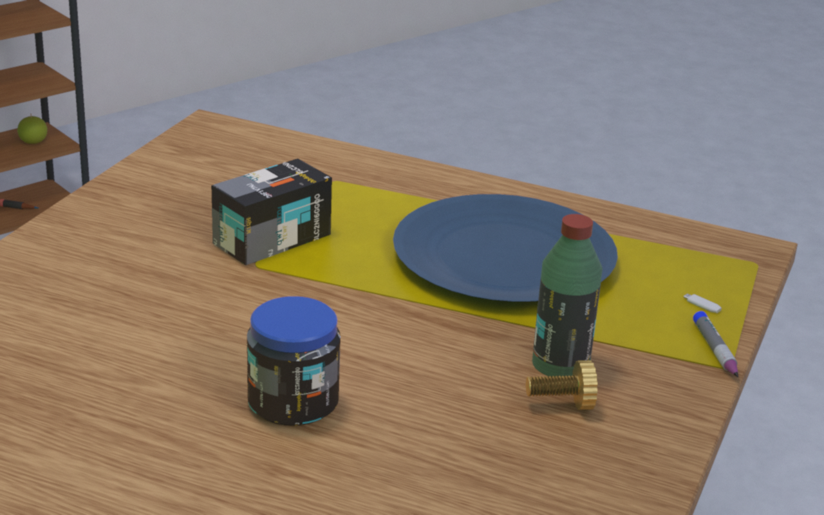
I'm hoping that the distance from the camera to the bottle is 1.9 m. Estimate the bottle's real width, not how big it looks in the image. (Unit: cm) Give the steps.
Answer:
Depth ≈ 138.8 cm
Endpoints: (539, 292), (598, 299)
Apparent size = √((598 - 539)² + (299 - 292)²) = 59 px
Focal length ≈ 1400 px
Real size = depth · apparent size / focal length = 138.8 · 59 / 1400 = 5.8 cm
